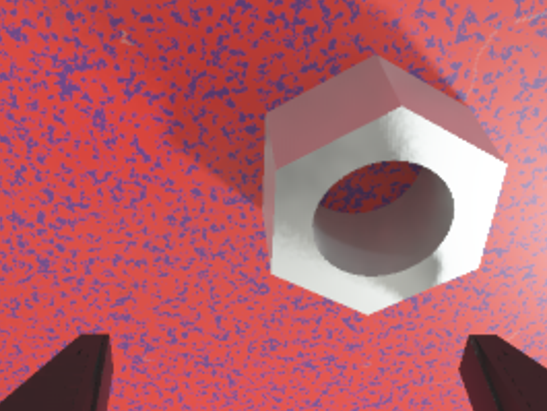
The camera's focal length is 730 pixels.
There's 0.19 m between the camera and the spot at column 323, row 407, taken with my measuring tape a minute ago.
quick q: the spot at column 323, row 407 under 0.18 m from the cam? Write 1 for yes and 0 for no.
0

